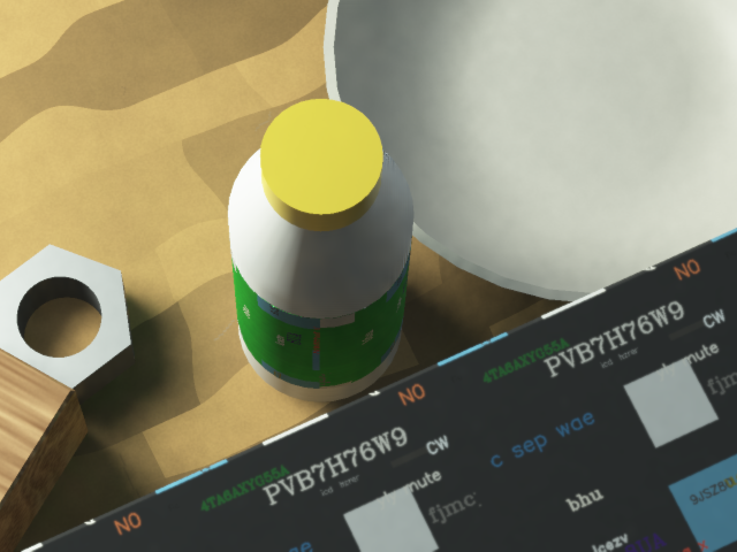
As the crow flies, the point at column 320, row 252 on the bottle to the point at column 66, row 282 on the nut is 12.8 cm.
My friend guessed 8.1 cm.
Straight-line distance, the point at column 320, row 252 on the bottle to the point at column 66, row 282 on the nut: 12.8 cm.
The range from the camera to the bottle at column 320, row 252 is 66.5 cm.
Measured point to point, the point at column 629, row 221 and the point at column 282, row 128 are 17.1 cm apart.
